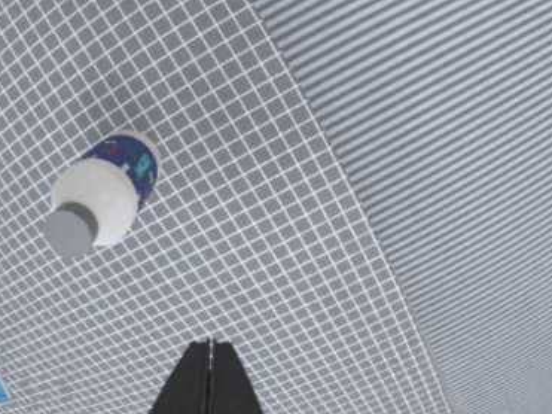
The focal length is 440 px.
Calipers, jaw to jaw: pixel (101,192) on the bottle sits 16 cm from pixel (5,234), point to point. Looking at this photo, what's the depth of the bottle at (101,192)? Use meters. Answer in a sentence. The camera is 0.191 m from the bottle at (101,192).
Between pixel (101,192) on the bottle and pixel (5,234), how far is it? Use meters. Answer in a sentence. I get 0.16 m.
